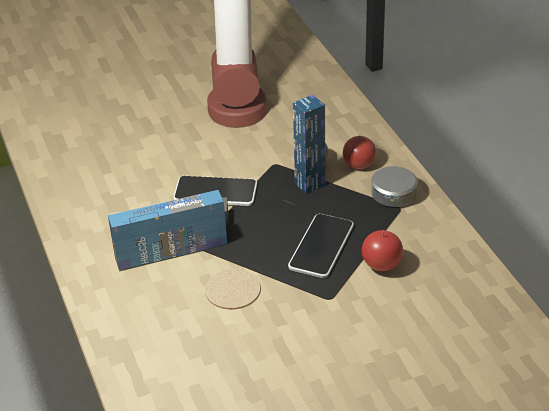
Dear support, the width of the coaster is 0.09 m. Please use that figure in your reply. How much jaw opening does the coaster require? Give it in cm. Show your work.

Physical size ≈ 9.0 cm (given)
Answer: 9.0 cm
